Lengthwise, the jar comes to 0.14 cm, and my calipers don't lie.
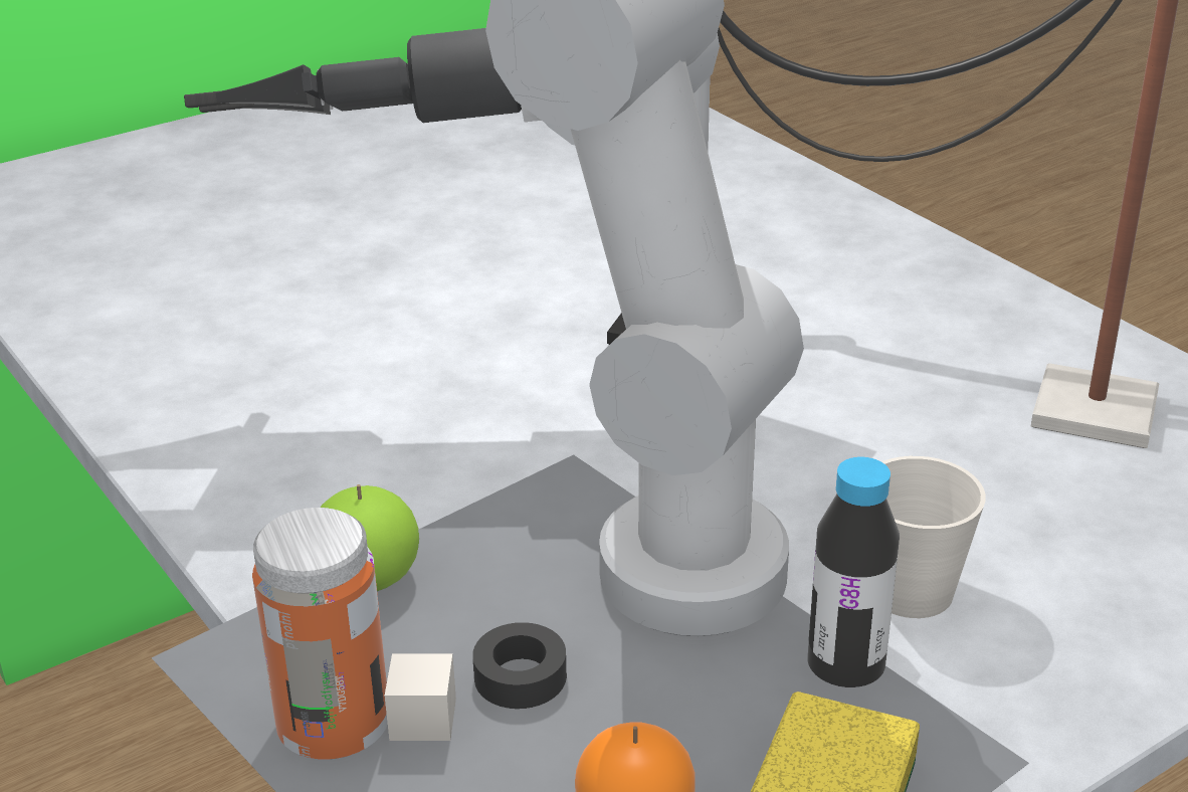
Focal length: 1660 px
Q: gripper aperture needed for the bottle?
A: Roughly 0.046 m
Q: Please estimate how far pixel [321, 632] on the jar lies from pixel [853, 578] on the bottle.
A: Roughly 0.301 m
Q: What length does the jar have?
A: About 0.144 m, going by the photo. Is 0.14 cm a typo?
